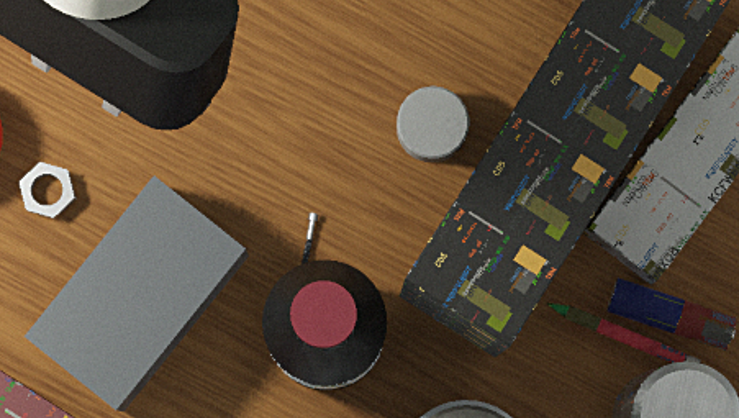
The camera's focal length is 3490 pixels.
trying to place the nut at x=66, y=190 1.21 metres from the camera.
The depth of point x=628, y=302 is 1.79 metres.
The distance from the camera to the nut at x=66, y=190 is 1.8 metres.
